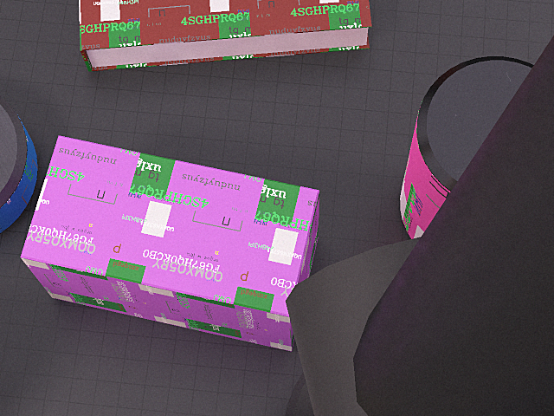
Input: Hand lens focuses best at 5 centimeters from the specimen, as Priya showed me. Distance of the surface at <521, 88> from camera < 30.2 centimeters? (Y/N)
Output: Y
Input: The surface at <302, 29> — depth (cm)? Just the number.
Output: 64.5
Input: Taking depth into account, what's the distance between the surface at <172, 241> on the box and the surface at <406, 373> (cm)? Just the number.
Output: 22.2
